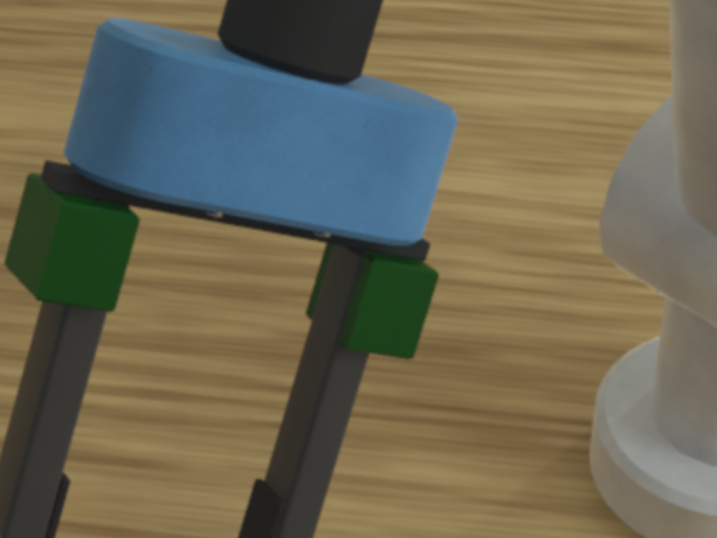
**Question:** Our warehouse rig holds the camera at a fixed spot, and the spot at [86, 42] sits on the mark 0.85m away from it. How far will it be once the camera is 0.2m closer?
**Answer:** Going by the figure you gave, it's 0.65m.

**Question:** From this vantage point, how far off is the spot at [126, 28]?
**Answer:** Depth: 0.419m.

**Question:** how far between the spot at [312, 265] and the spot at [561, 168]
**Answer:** I get 0.109m.

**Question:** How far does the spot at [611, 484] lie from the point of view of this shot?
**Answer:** The depth is 0.653m.

